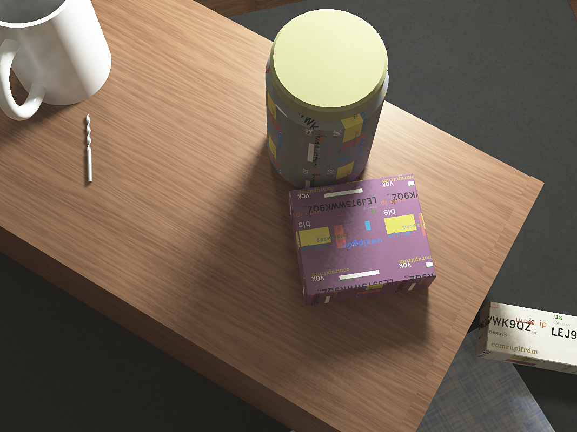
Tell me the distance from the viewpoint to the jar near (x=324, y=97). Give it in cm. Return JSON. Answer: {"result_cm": 44.1}
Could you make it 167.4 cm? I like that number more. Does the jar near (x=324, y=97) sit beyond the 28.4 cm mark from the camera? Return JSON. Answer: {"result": true}
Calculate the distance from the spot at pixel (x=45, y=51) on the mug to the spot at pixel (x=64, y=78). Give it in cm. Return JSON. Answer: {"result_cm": 3.6}
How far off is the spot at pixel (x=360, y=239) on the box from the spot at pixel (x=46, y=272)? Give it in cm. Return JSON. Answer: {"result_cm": 30.8}
